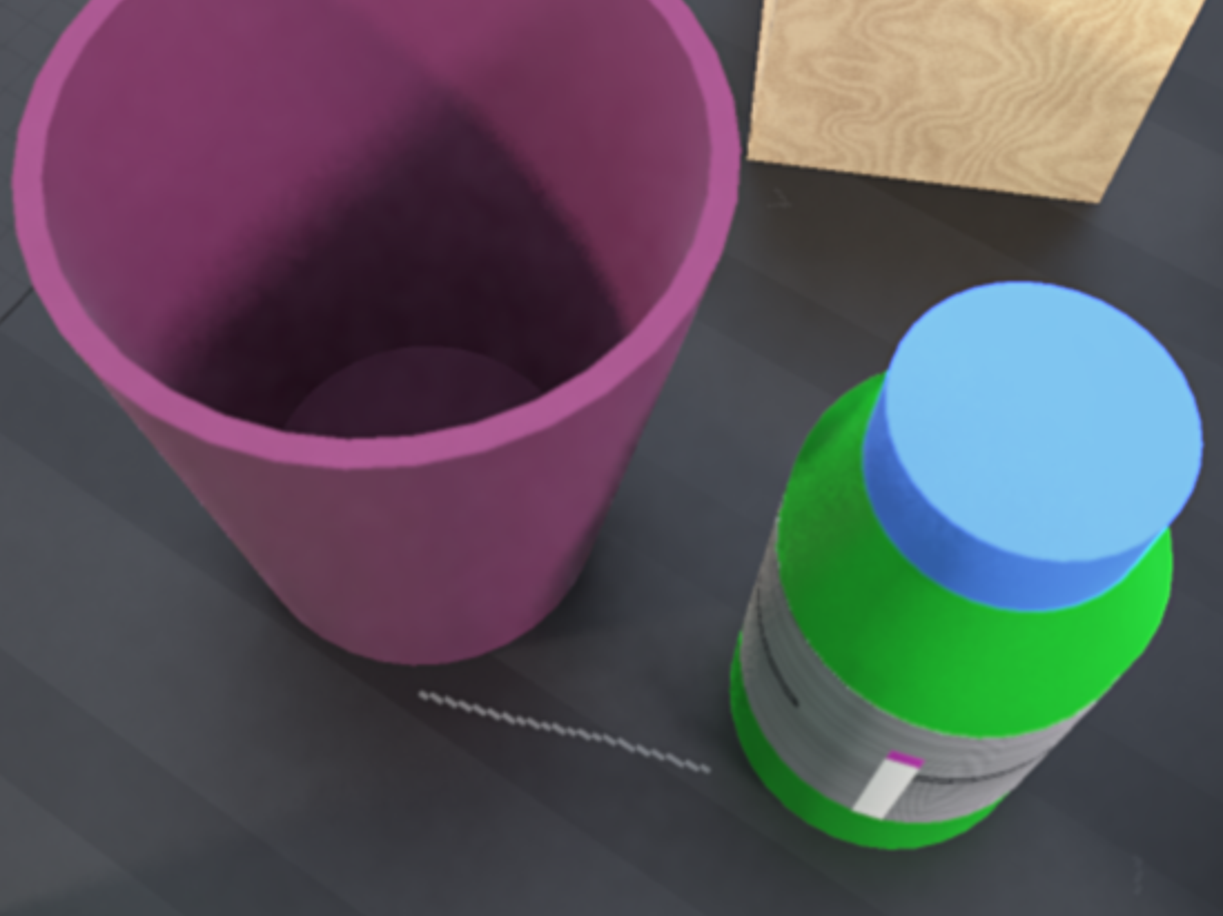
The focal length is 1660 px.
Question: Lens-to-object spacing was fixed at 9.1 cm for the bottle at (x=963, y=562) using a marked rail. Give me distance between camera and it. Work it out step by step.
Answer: Distance from the camera ≈ 9.1 cm (given)
There's nothing to calculate: the depth is 9.1 cm.
